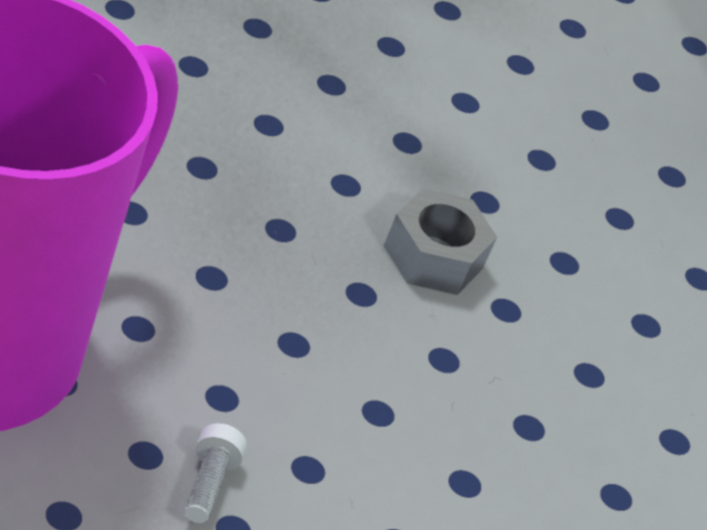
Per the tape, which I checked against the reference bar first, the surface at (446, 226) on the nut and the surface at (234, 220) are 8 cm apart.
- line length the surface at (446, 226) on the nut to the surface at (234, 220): 8 cm
